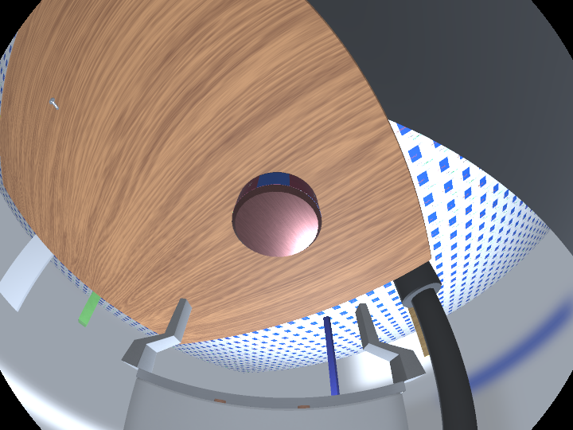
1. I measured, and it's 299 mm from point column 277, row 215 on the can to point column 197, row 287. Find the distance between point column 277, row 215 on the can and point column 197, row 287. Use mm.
299 mm
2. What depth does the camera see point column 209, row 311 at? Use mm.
467 mm
